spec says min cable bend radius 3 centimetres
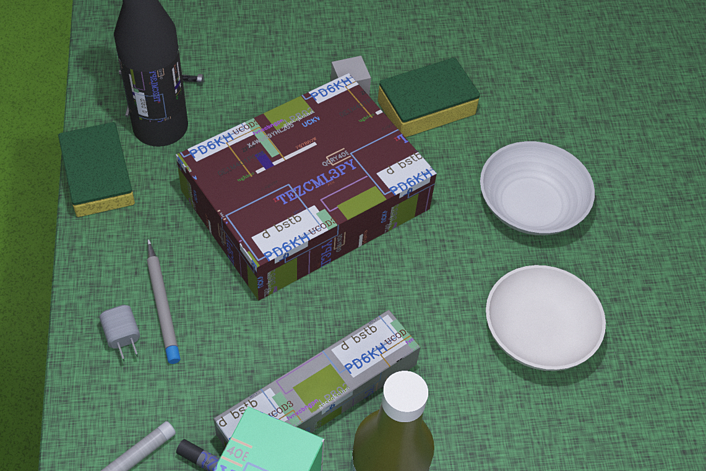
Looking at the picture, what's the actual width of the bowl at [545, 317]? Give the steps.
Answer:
Depth ≈ 95.9 cm
Opposite edges: (486, 318), (604, 318)
Apparent span = 604 − 486 = 118 px
Focal length ≈ 1030 px
Actual span = depth × apparent span ÷ focal length = 95.9 × 118 ÷ 1030 = 11.0 cm
